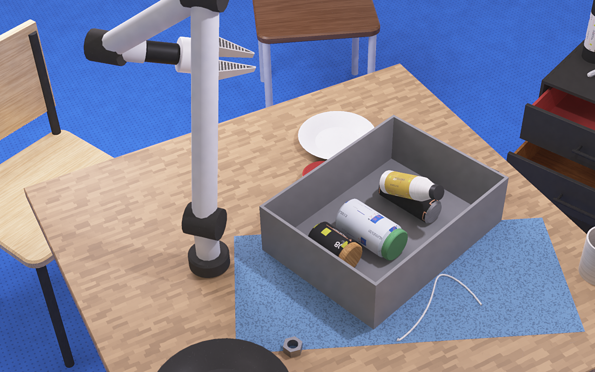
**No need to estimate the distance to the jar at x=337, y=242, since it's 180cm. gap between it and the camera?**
The depth is 180cm.

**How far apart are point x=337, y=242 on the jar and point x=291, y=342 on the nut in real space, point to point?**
Straight line: 22cm.

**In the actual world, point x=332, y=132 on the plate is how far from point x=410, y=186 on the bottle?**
37cm

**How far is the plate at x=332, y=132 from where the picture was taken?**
The depth is 216cm.

